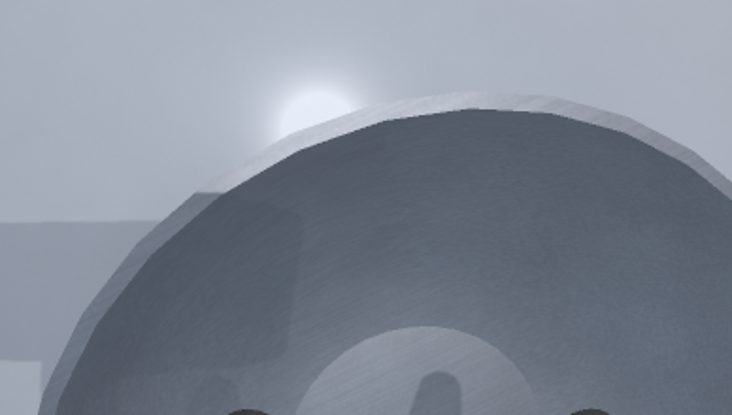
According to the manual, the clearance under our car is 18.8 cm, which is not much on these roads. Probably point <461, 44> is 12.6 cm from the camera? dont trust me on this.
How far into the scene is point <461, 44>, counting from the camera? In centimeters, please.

Approx. 19.3 cm

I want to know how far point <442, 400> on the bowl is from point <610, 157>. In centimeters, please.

Approx. 8.3 cm

